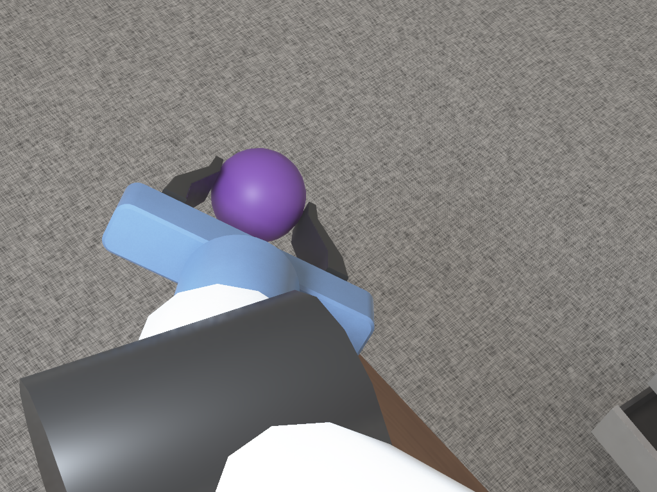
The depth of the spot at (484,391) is 175.8 cm.
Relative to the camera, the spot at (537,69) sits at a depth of 218.2 cm.
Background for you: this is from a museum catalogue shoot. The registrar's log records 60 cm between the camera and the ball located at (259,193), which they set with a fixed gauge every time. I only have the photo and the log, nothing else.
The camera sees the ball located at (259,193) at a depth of 60 cm.
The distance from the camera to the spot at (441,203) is 189.8 cm.
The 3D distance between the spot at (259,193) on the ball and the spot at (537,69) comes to 161.5 cm.
